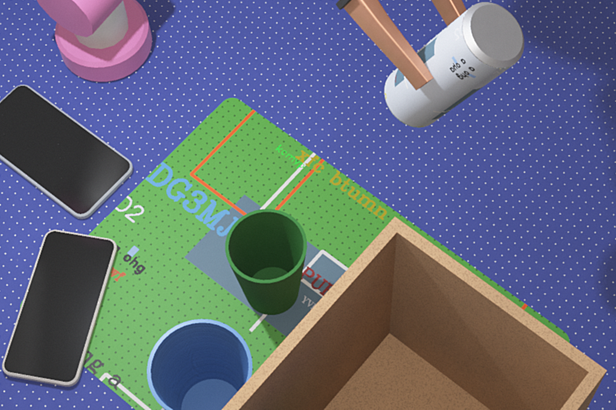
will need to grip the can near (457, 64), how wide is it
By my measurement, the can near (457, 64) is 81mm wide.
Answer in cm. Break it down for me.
Real size = 8.1 cm (your figure)
So the width is 8.1 cm.
